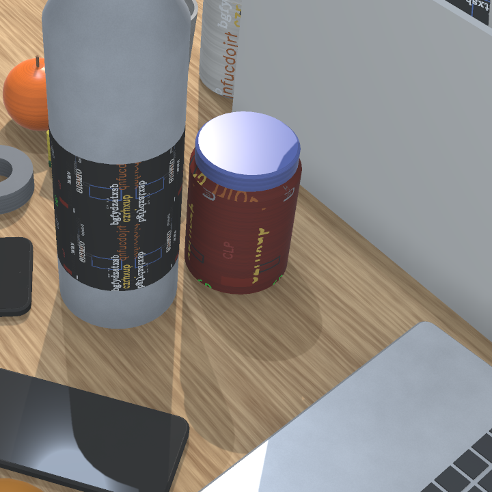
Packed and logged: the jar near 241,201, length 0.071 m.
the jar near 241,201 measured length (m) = 0.071
